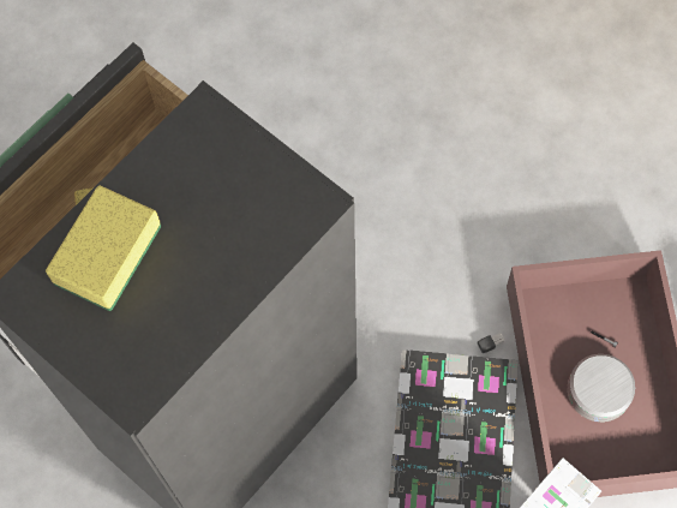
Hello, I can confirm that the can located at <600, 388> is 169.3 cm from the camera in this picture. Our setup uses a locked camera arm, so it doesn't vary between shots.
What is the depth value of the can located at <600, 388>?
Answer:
169.3 cm.
